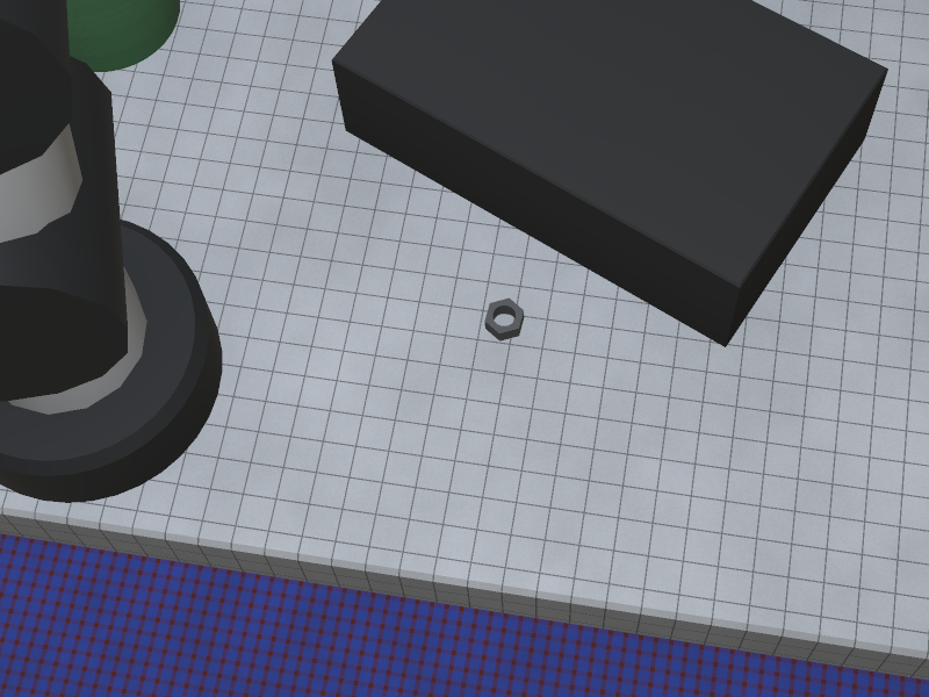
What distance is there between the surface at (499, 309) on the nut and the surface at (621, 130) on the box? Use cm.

7.9 centimetres.

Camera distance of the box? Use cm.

57.6 centimetres.

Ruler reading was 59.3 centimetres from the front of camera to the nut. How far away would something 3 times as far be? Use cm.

177.9 centimetres.

